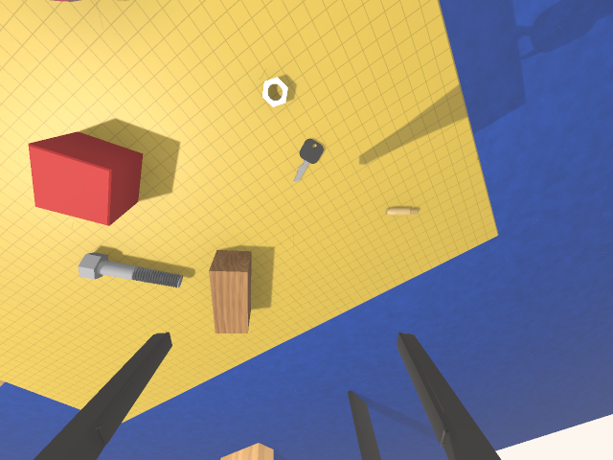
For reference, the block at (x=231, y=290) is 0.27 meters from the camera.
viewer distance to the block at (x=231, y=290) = 0.27 meters
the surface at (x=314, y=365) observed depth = 1.77 meters
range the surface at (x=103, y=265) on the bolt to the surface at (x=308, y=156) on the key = 0.24 meters
